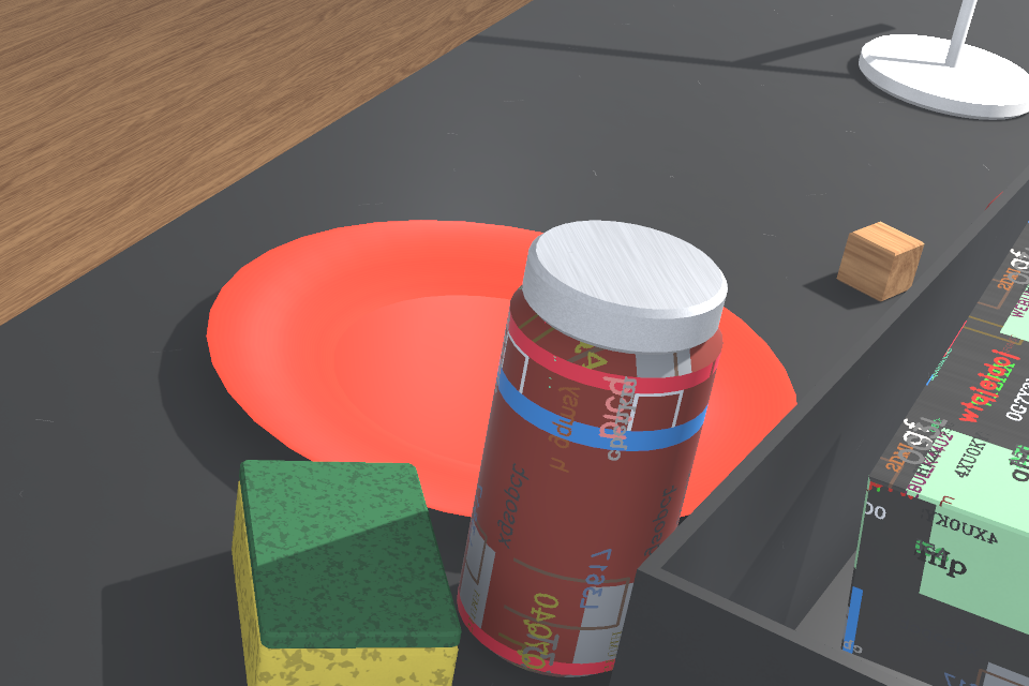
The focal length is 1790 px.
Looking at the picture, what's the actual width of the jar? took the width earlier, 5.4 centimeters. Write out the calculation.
Physical span = 5.4 cm, as given
Answer: 5.4 cm
